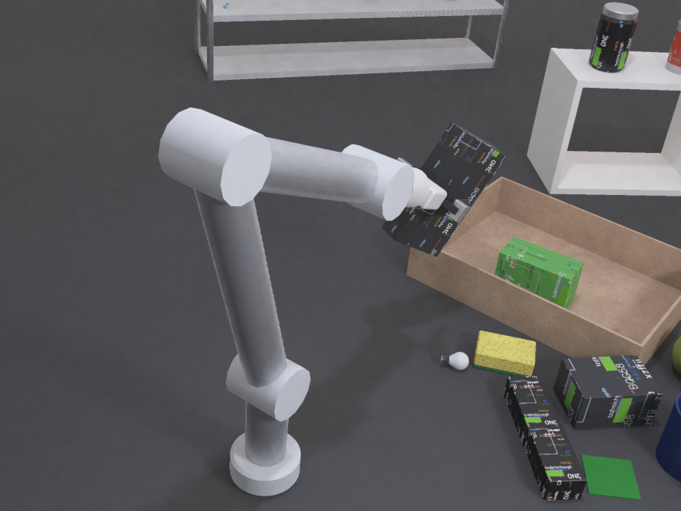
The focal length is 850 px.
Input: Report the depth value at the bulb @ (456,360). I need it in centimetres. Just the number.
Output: 124.3
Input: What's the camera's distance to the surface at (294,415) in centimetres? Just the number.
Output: 115.4
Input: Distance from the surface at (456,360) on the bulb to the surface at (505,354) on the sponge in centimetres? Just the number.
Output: 7.2
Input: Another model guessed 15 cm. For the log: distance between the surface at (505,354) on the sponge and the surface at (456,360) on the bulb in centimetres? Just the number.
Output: 7.2
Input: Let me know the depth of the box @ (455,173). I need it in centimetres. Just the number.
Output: 117.4
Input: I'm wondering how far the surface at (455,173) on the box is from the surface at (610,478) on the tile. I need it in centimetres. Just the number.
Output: 44.9
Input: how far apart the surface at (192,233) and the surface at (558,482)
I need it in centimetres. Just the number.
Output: 76.6
